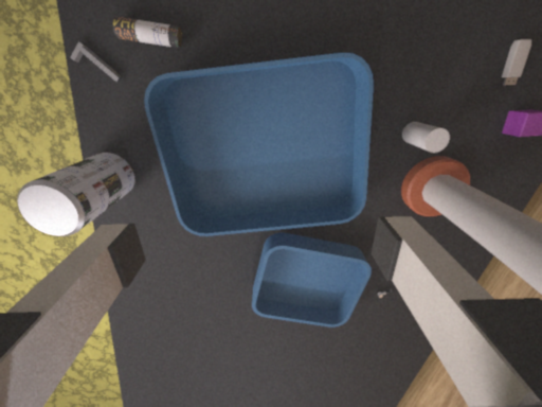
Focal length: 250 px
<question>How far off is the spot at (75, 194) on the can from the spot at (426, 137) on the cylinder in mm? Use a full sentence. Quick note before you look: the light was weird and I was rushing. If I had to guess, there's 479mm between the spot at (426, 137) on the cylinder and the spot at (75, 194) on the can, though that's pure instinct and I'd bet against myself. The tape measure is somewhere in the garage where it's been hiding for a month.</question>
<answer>Measured point to point, the spot at (426, 137) on the cylinder and the spot at (75, 194) on the can are 396mm apart.</answer>
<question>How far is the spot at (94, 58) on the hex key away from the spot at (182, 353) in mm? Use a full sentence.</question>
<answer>The distance from the spot at (94, 58) on the hex key to the spot at (182, 353) is 555mm.</answer>
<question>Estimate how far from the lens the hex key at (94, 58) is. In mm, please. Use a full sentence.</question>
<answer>The depth of the hex key at (94, 58) is 304mm.</answer>
